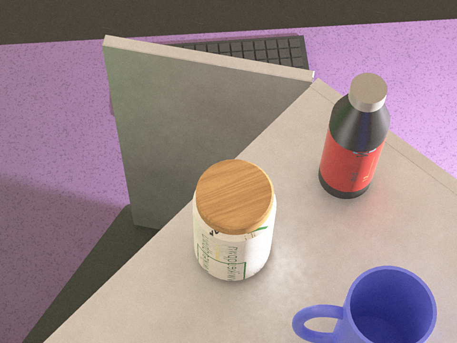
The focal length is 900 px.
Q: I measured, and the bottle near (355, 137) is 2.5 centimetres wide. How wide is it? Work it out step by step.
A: Actual span ≈ 2.5 cm, as given
Answer: 2.5 cm
